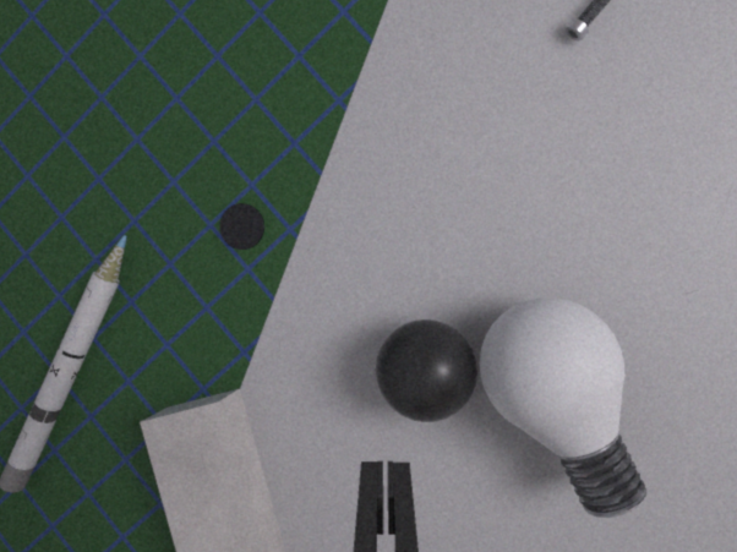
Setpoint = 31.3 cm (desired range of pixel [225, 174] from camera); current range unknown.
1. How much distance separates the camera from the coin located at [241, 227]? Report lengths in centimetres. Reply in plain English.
The camera is separated from the coin located at [241, 227] by 25.8 cm.
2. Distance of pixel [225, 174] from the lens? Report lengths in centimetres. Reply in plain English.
The range from the camera to pixel [225, 174] is 26.1 cm.
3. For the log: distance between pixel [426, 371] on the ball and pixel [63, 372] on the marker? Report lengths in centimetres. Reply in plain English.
From pixel [426, 371] on the ball to pixel [63, 372] on the marker it is 18.5 cm.
